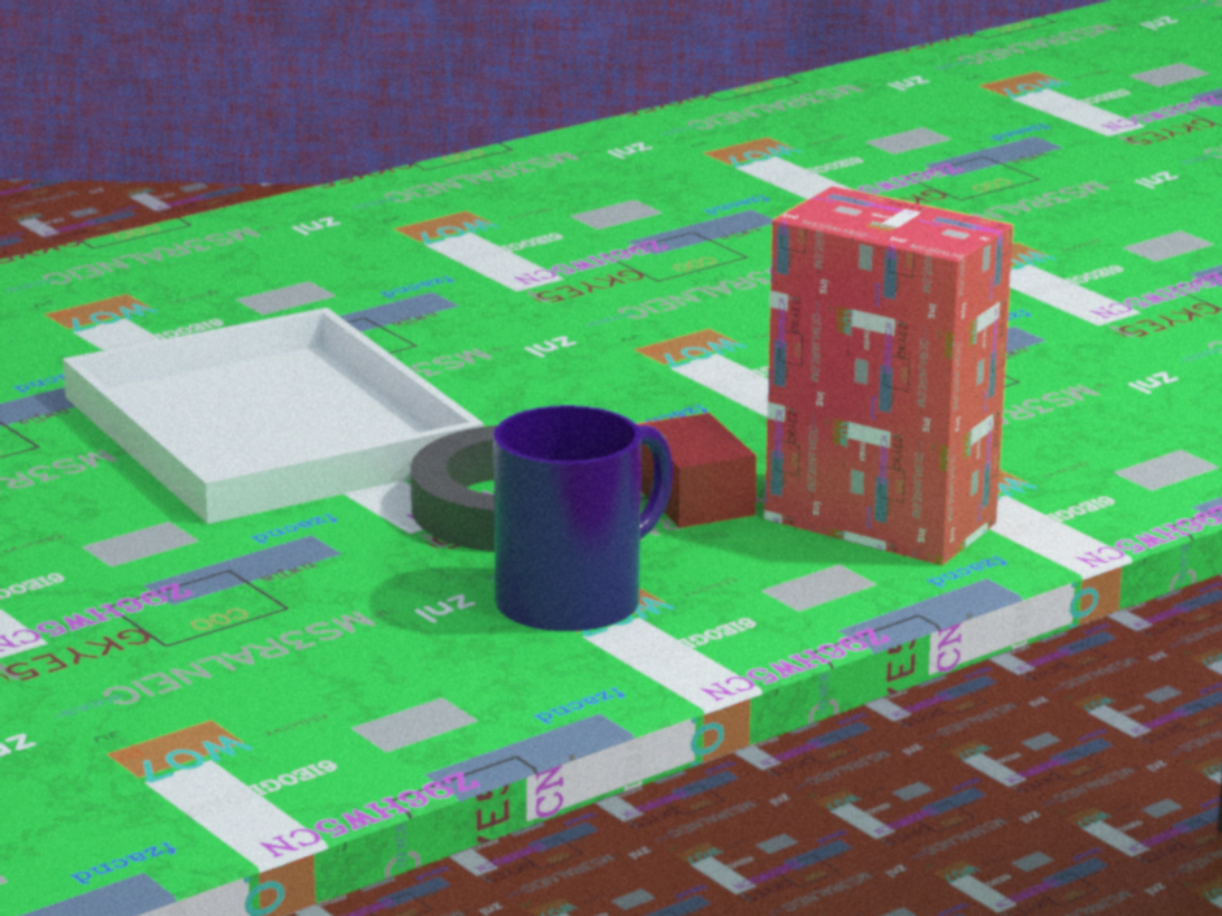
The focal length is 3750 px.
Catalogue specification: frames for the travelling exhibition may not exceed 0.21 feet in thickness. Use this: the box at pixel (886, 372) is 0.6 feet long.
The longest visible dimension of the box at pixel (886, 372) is 0.6 feet.
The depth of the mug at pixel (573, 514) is 6.1 feet.
